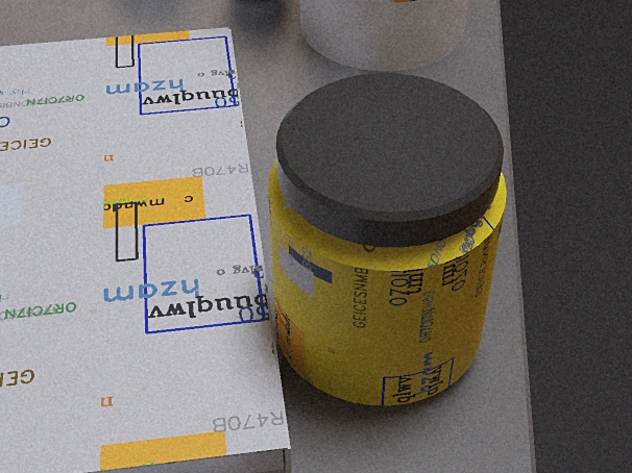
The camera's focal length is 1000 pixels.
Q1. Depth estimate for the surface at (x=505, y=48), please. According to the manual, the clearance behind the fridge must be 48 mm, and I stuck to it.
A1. 1733 mm

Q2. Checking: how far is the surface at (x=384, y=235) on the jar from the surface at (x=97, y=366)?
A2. 122 mm

